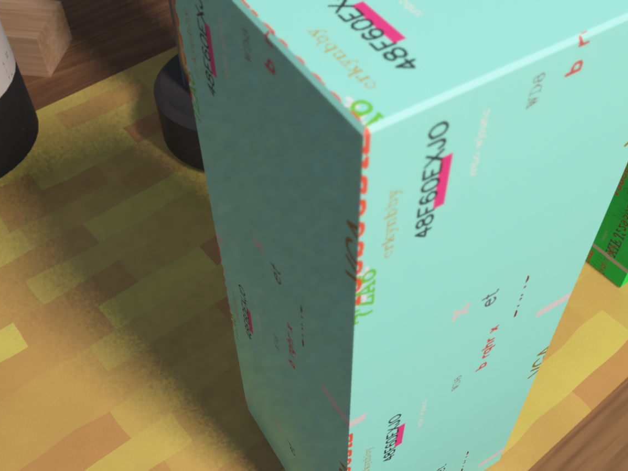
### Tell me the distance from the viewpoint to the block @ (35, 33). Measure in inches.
16.6

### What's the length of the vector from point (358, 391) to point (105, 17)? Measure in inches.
15.1

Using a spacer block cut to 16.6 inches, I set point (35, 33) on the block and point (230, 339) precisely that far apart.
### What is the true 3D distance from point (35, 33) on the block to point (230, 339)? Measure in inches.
16.6

